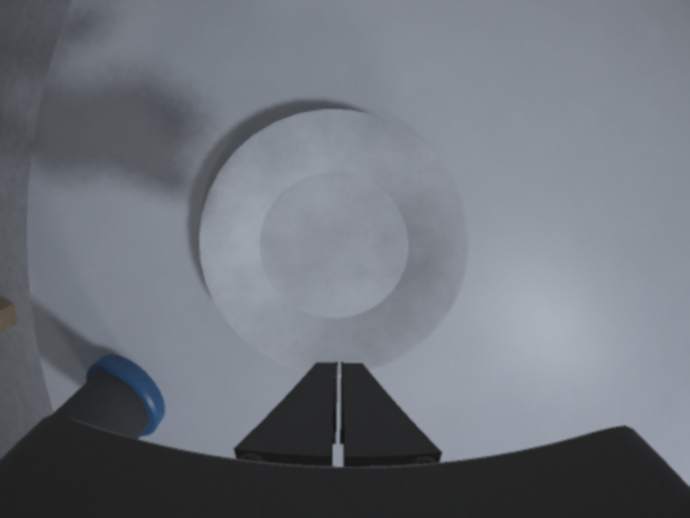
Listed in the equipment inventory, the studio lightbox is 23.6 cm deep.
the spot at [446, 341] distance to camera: 25.2 cm.
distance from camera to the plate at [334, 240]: 22.9 cm.
